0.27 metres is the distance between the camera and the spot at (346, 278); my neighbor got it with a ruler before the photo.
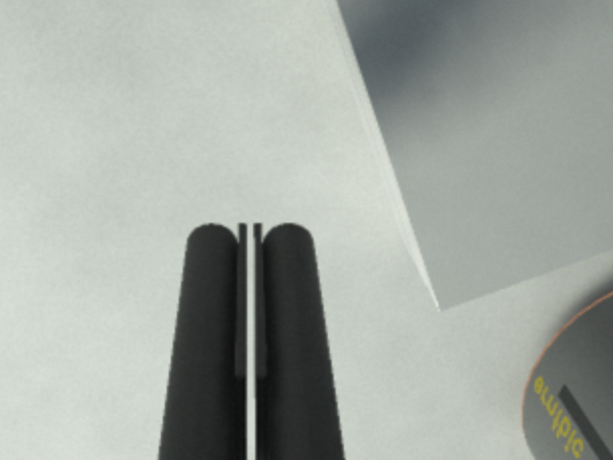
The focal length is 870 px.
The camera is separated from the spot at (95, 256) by 0.25 metres.
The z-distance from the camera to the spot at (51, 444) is 0.28 metres.
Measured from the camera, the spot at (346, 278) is 0.27 metres away.
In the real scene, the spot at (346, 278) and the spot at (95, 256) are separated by 0.08 metres, point to point.
